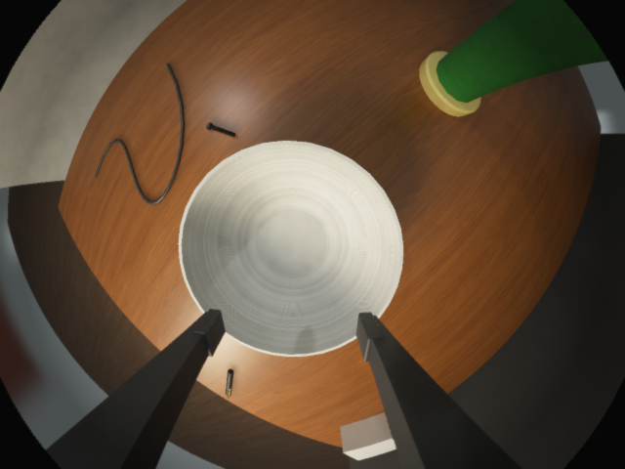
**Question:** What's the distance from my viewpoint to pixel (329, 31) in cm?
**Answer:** 17.5 cm

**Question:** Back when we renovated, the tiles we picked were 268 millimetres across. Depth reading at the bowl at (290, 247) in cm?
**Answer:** 22.8 cm

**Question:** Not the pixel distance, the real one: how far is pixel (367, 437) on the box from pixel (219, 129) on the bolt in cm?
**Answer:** 55.1 cm

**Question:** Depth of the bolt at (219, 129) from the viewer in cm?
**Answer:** 19.7 cm

